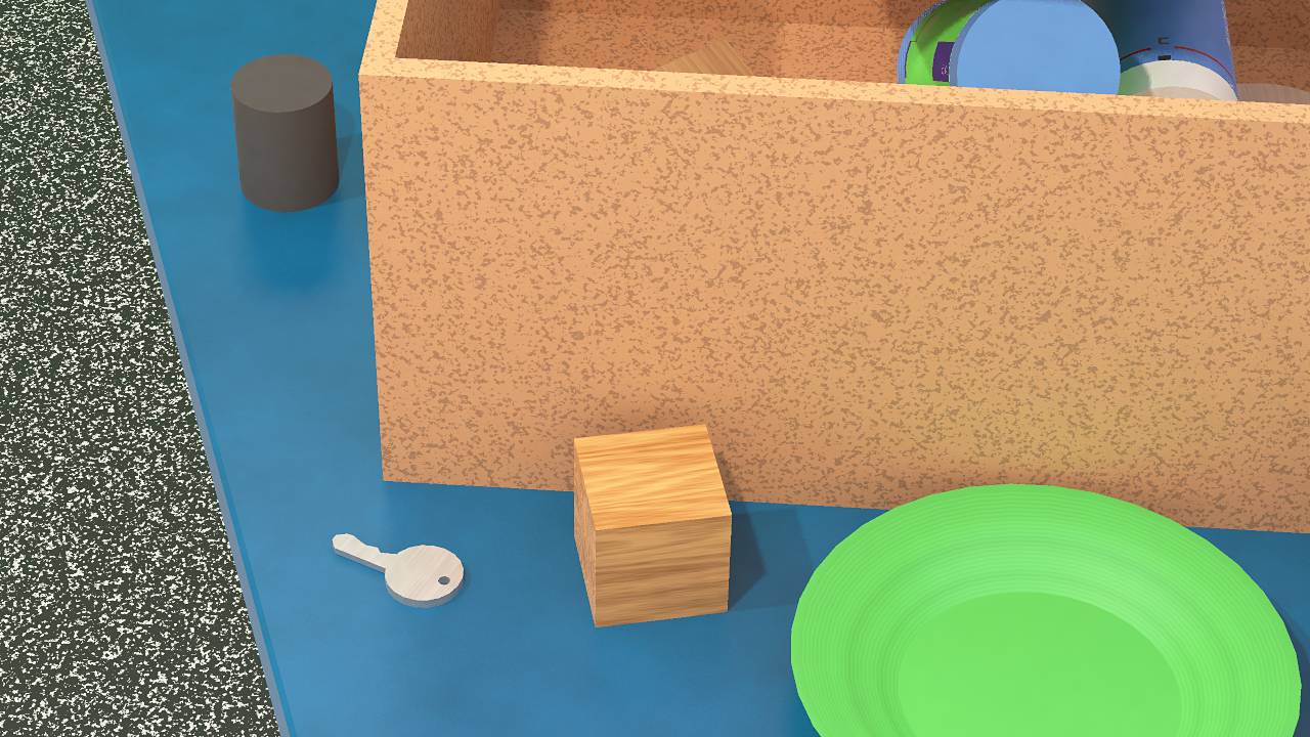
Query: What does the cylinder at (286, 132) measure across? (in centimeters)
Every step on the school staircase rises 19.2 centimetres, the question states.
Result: It's about 3.8 centimetres across.
